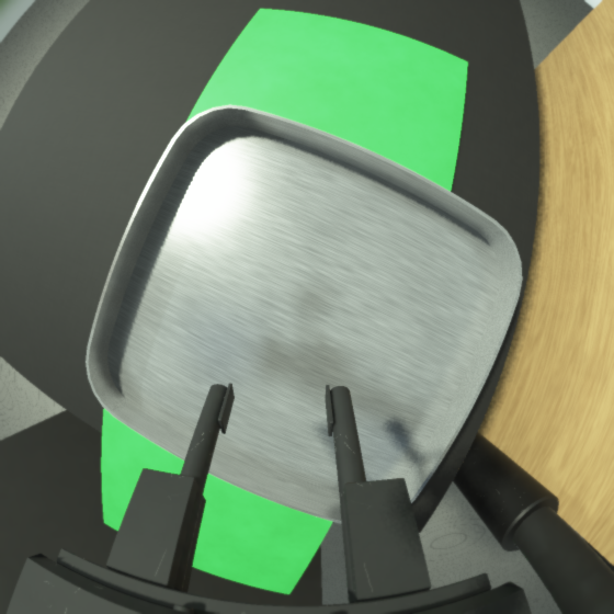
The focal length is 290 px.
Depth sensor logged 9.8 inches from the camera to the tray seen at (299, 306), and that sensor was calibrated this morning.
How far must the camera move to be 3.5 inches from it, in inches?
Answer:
6.3 inches
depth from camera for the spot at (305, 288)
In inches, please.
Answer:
~9.8 inches
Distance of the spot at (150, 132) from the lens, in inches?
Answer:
~9.9 inches
